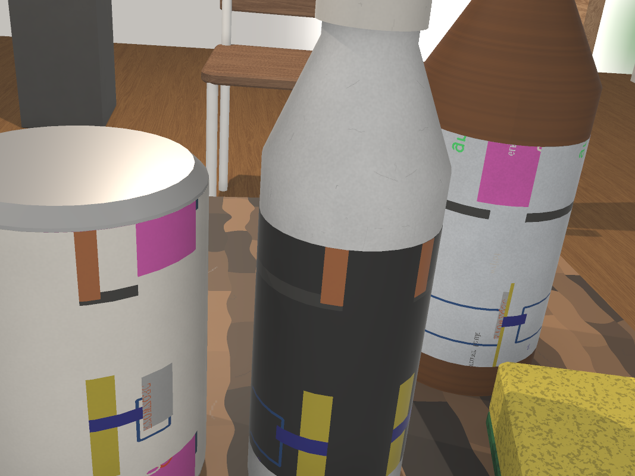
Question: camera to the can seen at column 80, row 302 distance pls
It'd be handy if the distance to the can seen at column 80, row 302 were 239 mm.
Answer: 169 mm.

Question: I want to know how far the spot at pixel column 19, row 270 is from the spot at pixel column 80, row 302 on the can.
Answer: 16 mm.

